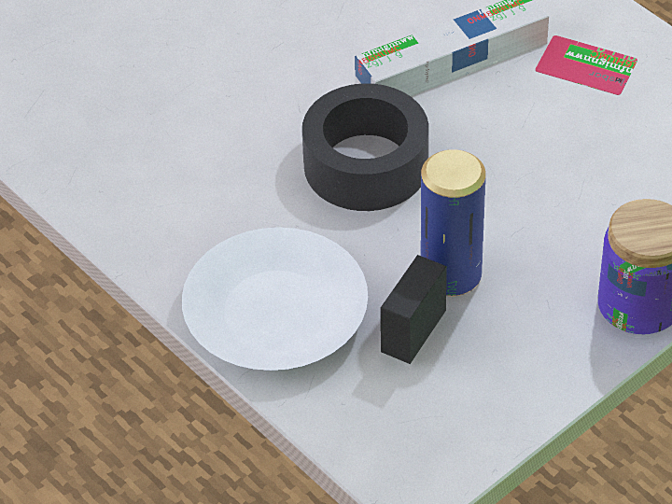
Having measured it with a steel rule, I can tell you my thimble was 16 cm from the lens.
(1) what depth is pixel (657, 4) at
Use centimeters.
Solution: 322 cm
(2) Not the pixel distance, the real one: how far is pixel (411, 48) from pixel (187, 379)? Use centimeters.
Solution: 95 cm
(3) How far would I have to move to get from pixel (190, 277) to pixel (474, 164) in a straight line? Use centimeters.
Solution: 27 cm
